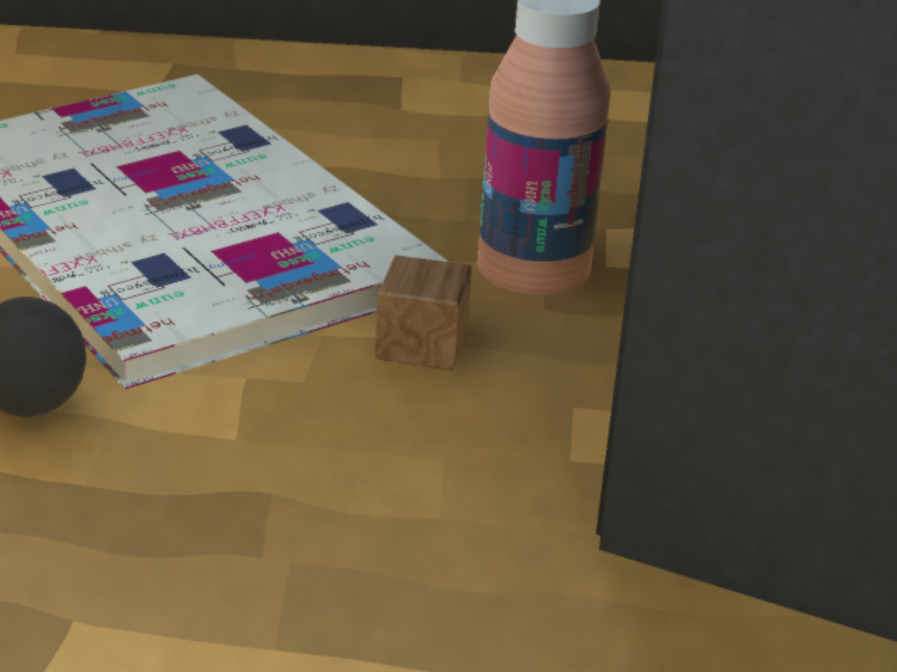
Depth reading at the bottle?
67.9 cm
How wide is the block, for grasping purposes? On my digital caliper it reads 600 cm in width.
600 cm can't be right. It looks like about 3.3 cm.
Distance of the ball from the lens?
62 cm
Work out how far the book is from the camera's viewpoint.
73.9 cm
